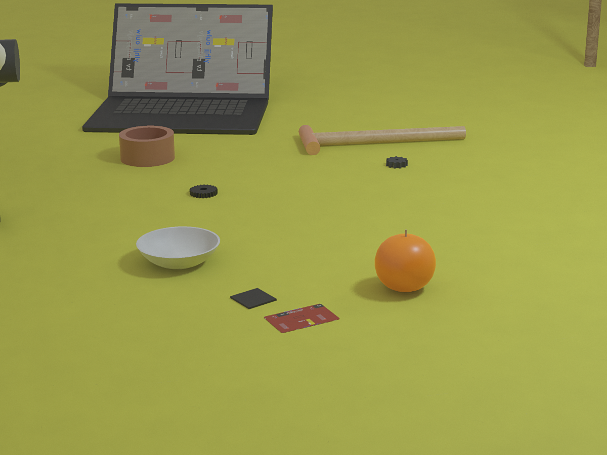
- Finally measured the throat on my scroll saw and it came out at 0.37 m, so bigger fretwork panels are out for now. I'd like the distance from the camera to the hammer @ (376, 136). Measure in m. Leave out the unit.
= 2.24
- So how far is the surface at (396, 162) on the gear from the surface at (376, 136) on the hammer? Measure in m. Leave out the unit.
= 0.14
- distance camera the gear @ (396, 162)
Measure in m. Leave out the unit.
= 2.11
